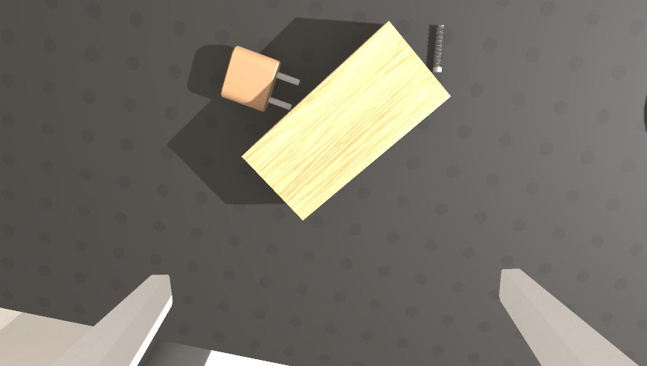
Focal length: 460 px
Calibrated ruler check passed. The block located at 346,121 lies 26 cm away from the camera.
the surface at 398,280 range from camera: 32.1 cm
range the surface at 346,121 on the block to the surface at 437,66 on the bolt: 6.7 cm
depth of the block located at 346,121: 26 cm
